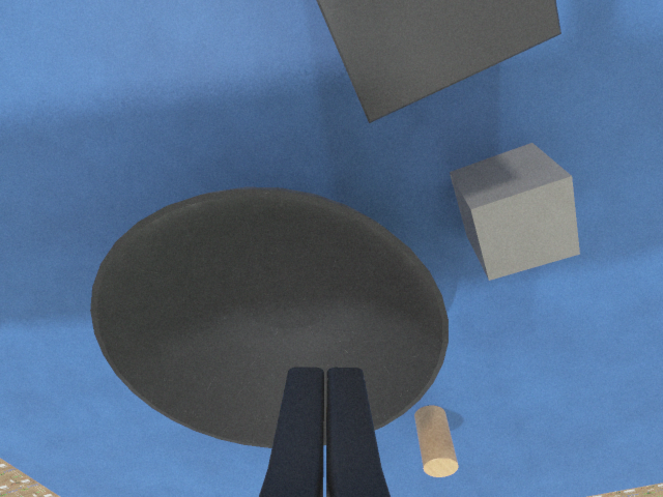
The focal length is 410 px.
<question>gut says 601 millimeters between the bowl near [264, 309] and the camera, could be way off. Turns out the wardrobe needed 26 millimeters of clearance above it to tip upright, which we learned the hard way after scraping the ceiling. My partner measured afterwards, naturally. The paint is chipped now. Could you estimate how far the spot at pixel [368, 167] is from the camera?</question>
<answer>225 millimeters</answer>
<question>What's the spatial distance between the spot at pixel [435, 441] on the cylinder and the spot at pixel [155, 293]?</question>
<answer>227 millimeters</answer>
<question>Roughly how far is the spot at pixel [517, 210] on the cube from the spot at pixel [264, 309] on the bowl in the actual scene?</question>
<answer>167 millimeters</answer>
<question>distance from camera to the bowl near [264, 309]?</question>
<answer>277 millimeters</answer>
